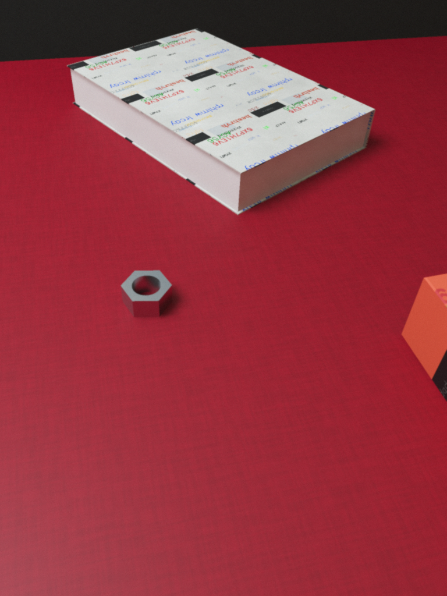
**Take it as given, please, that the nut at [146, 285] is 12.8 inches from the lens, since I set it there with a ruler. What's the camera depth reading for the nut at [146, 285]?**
12.8 inches

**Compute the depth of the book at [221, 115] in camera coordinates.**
16.4 inches

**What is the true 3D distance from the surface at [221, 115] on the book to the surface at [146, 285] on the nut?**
6.4 inches

